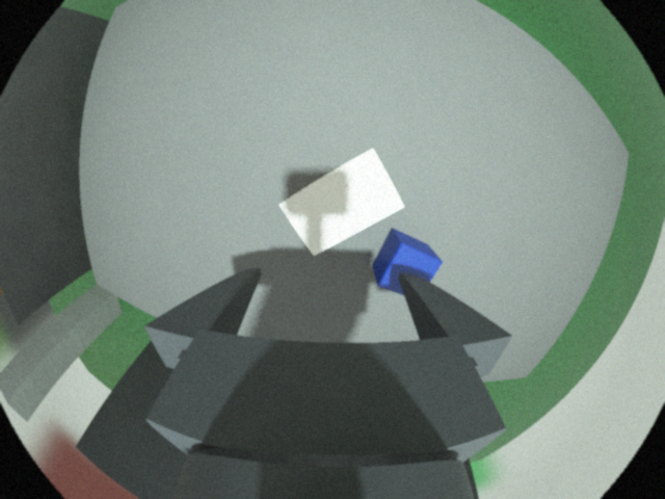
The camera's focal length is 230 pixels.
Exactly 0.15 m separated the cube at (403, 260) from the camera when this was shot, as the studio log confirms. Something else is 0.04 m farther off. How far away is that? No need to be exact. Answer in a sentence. That would be 0.19 m.
